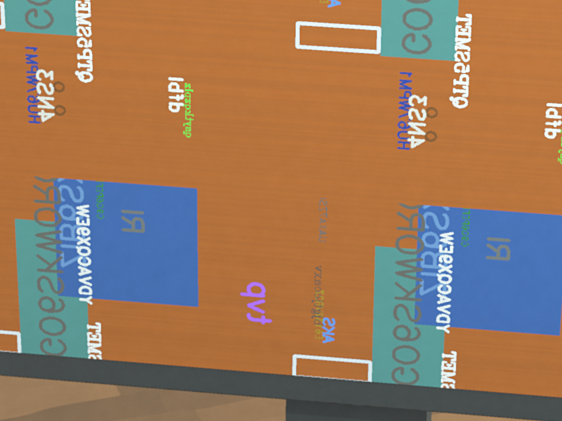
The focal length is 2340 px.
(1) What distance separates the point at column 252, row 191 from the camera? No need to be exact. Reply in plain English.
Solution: Close to 86 cm.
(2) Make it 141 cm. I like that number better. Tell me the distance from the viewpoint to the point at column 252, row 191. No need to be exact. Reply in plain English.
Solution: Close to 86 cm.
